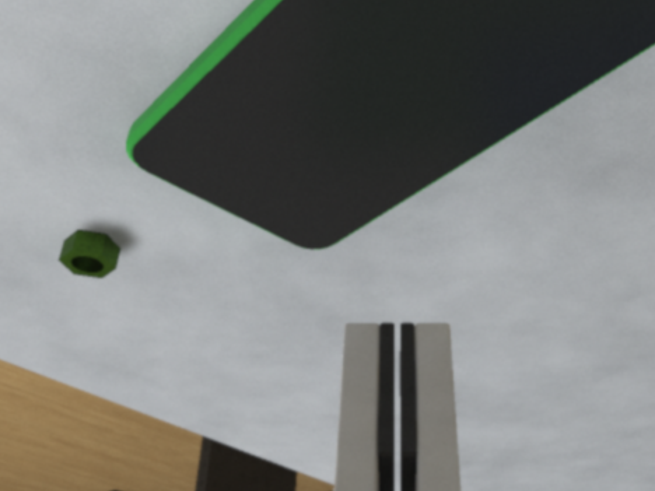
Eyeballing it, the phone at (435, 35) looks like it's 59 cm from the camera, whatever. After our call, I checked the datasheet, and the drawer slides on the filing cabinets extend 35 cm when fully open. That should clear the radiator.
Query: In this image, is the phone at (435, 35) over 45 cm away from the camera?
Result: No.
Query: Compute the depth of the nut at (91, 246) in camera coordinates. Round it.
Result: 25 cm.
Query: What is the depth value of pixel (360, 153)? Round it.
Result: 21 cm.
